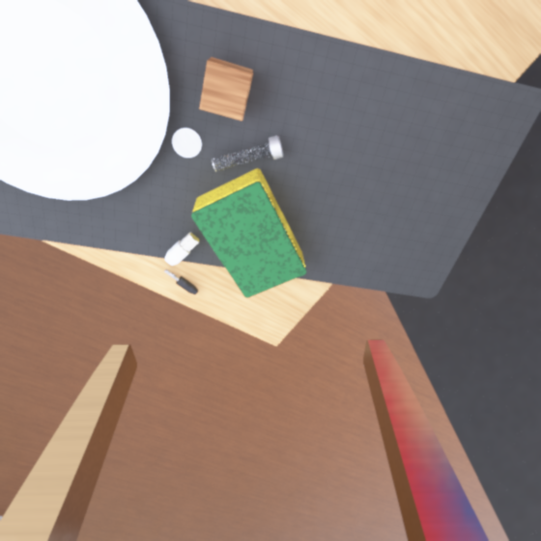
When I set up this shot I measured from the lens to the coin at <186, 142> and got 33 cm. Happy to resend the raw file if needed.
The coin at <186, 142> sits 33 cm from the camera.
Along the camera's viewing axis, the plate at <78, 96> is 30.4 cm out.
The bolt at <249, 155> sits 32.7 cm from the camera.
